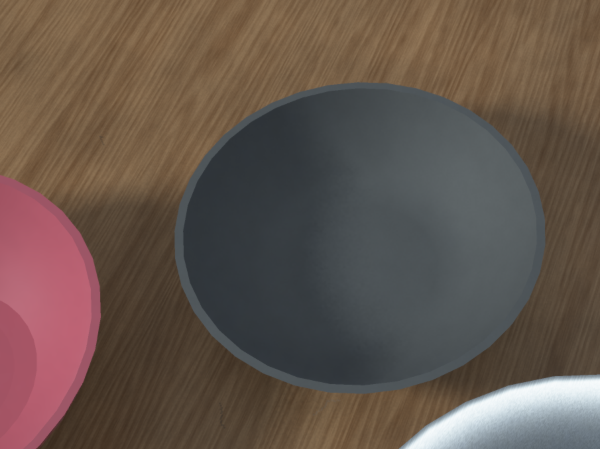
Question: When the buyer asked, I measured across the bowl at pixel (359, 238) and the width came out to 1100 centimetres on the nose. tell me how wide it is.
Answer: Roughly 13 centimetres. The 1100 centimetres figure must have the wrong number or unit.

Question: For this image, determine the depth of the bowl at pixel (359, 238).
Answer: approx. 41 centimetres

